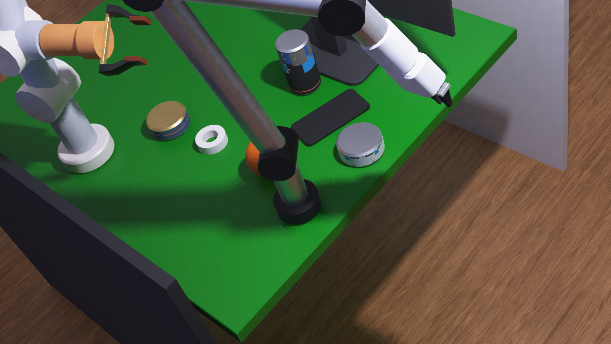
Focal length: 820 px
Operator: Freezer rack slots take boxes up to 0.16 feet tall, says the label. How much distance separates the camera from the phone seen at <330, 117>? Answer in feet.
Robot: approx. 5.2 feet
